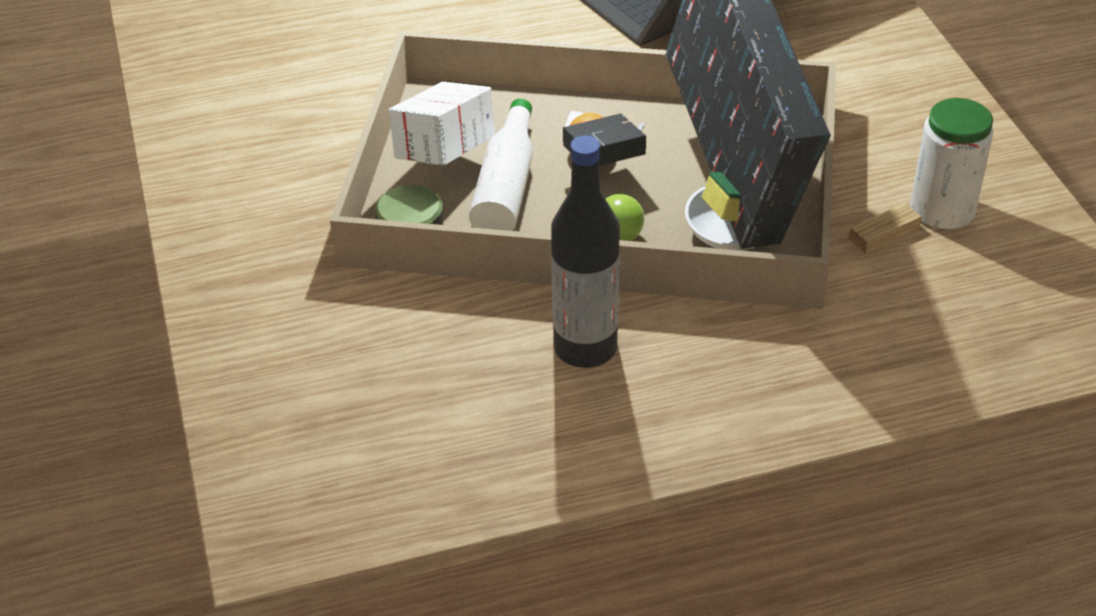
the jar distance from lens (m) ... 1.96
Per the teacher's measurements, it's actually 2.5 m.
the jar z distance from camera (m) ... 2.5
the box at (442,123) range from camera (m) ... 2.56
